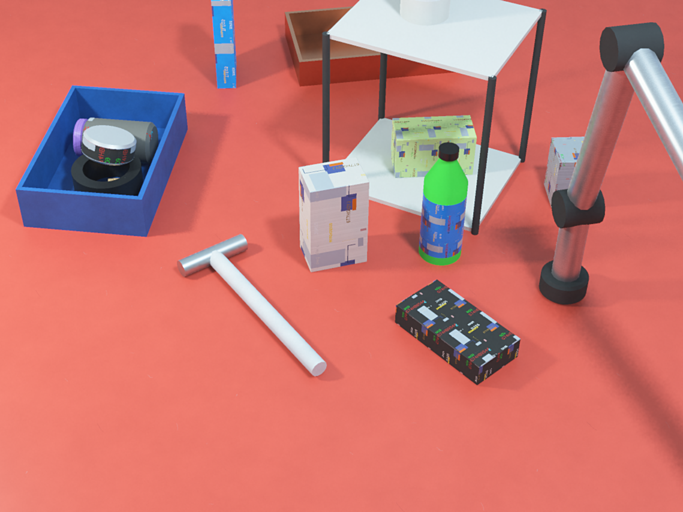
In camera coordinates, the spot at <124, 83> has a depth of 2.11 meters.
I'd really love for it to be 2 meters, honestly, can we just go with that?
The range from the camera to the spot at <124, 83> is 2.11 meters.
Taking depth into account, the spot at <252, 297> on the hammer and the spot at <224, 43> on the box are 0.6 meters apart.
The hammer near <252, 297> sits 1.64 meters from the camera.
